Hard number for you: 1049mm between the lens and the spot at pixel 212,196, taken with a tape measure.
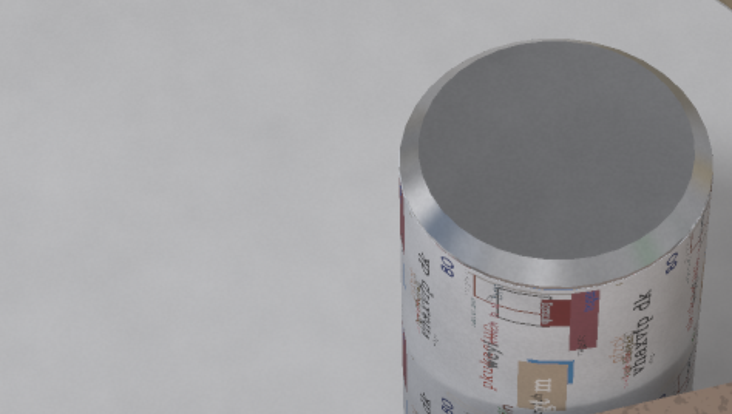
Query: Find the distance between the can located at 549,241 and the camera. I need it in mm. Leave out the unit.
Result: 863
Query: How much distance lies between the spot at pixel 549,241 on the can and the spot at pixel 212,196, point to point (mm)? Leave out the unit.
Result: 206
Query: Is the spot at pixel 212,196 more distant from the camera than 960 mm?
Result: Yes.
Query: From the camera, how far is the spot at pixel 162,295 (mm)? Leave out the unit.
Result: 1028
